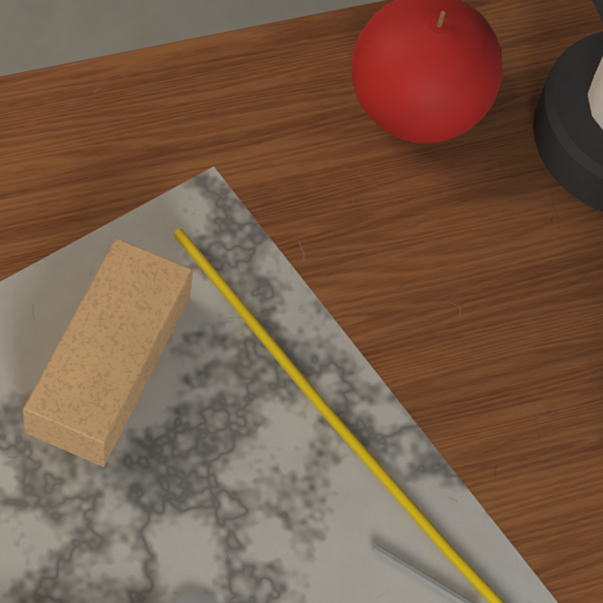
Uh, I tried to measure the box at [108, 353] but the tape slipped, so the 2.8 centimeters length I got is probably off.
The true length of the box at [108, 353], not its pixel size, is 10.9 centimeters.
